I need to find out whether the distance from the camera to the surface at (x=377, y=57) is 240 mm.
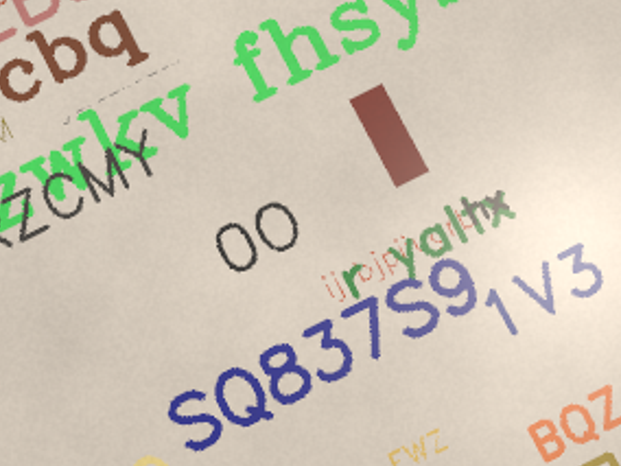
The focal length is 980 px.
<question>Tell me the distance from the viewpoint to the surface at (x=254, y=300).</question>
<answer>170 mm</answer>
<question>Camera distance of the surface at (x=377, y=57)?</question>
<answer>178 mm</answer>
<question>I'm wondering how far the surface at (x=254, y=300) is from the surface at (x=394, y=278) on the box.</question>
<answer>25 mm</answer>
